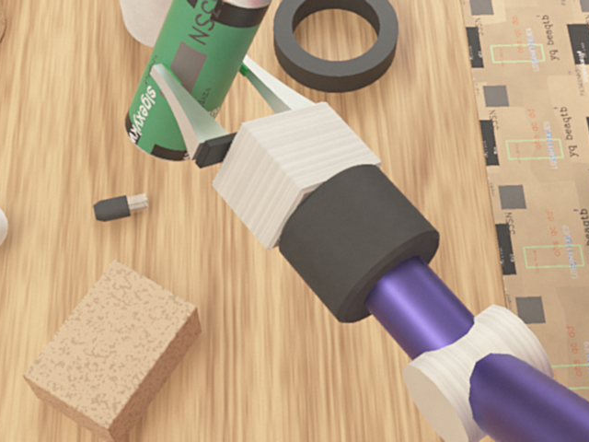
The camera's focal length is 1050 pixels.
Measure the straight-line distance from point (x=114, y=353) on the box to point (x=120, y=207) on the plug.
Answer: 5.5 inches
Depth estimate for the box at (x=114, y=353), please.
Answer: 28.7 inches
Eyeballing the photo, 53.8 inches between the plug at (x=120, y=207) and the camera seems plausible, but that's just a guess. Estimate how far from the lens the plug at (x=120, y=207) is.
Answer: 32.4 inches
